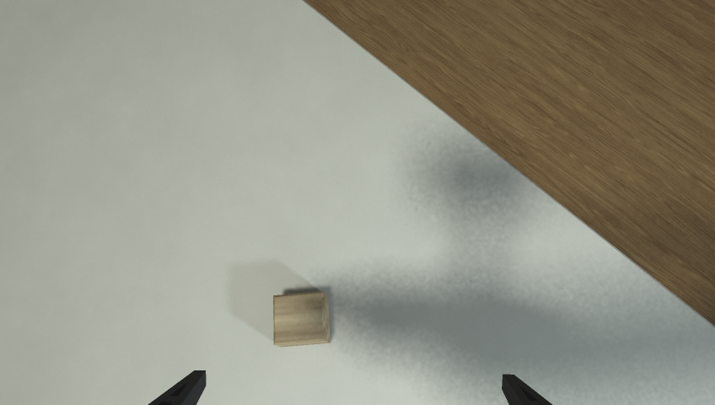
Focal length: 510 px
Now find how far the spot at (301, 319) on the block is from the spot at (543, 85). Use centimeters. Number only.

104.2

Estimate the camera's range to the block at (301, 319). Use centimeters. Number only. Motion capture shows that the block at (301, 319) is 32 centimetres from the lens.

32

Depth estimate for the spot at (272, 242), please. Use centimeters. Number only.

36.3

